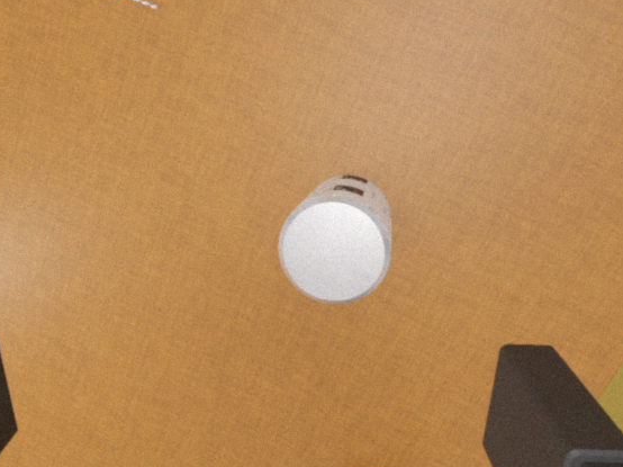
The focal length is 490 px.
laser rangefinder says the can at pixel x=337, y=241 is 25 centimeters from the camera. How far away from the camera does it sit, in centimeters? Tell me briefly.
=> According to the information above, 25 centimeters.
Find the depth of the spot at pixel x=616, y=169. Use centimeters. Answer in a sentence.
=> That's 30.2 centimeters.
